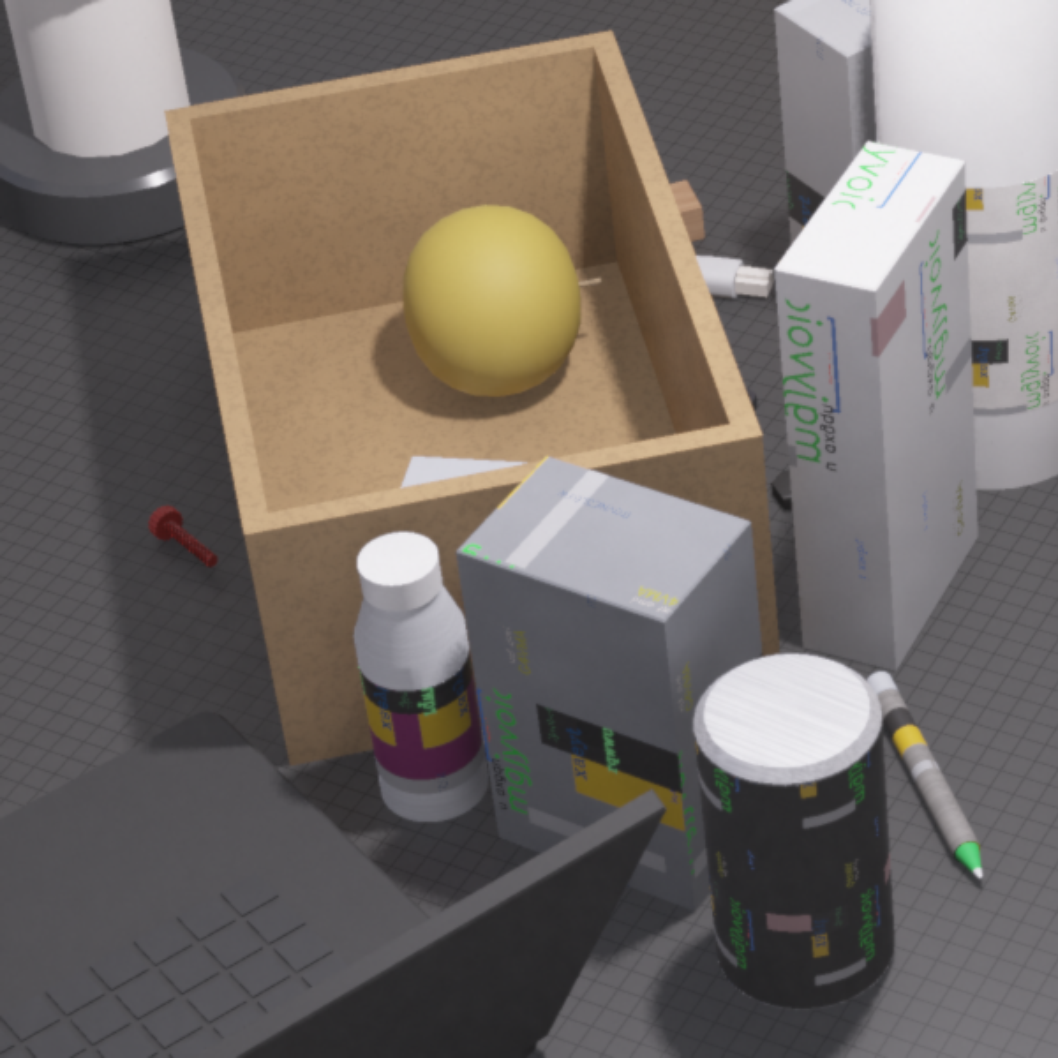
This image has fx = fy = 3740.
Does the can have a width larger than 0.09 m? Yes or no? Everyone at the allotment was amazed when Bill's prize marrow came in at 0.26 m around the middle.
no
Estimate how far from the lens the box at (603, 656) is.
around 1.34 m
